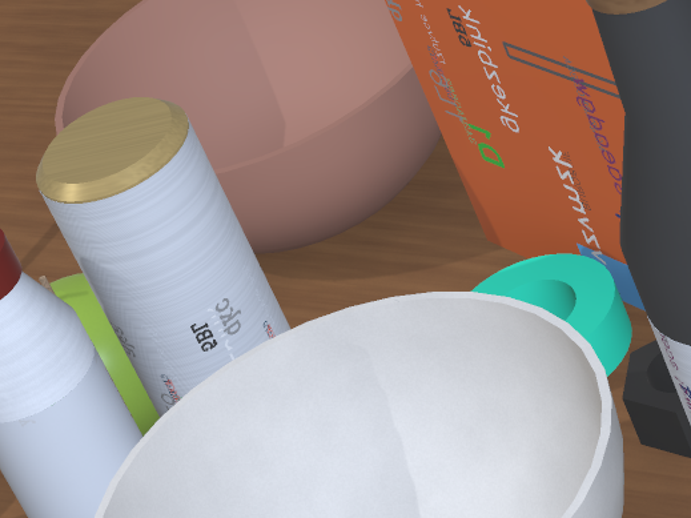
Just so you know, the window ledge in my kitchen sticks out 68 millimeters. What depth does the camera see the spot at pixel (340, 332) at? 927 millimeters
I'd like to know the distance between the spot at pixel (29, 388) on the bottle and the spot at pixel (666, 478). 204 millimeters
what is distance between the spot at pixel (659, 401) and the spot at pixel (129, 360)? 182 millimeters
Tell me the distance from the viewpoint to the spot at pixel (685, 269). 761 millimeters
